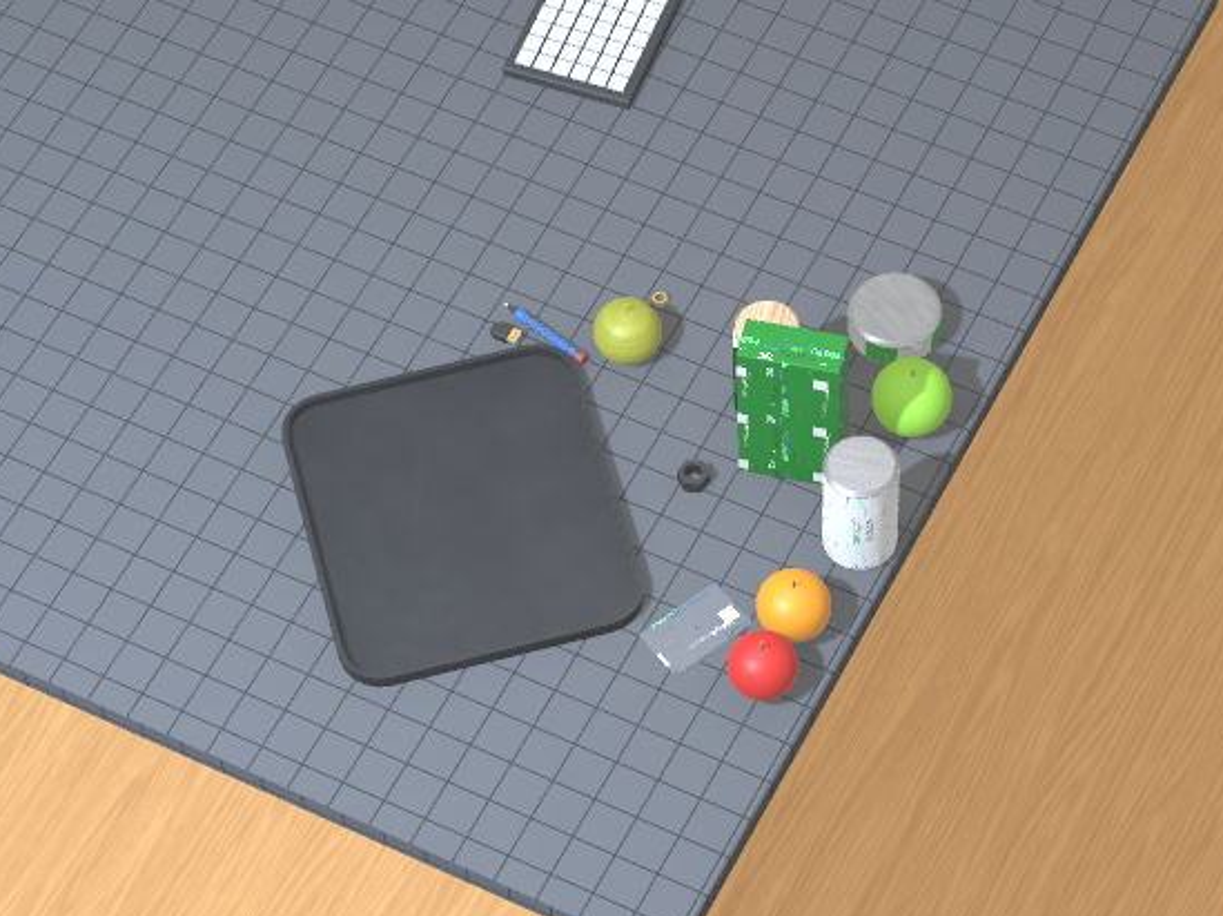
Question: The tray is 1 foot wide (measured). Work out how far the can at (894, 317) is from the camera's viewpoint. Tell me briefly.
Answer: It's 13 feet away.

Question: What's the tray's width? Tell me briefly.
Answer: No need to estimate: it's 1 foot.

